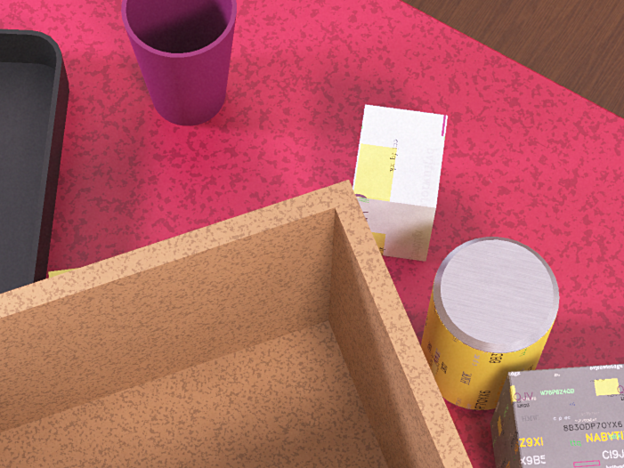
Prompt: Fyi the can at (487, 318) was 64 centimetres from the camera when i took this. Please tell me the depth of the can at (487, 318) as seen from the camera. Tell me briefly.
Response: 64 centimetres.

